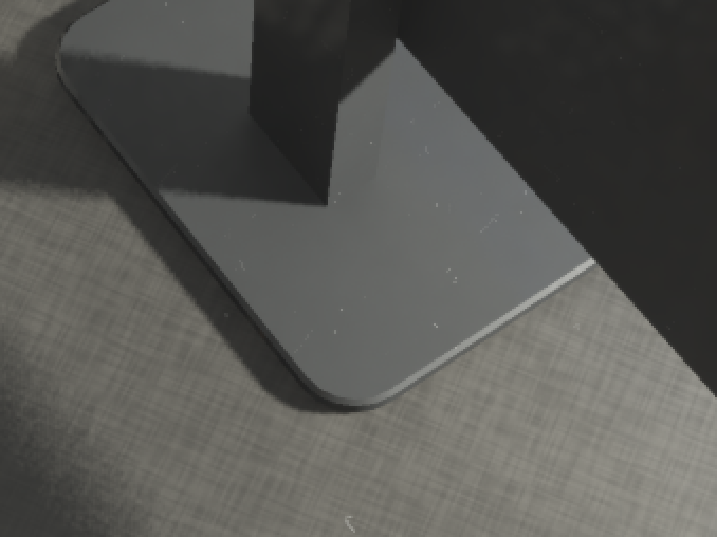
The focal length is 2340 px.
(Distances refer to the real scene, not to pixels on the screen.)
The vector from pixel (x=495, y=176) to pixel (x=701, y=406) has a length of 12.6 centimetres.
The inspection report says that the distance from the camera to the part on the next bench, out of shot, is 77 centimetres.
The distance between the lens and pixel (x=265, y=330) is 93.4 centimetres.
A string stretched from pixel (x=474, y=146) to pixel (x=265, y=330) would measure 12.3 centimetres.
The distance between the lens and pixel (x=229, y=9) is 100.4 centimetres.
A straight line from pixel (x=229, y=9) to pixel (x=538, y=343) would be 19.8 centimetres long.
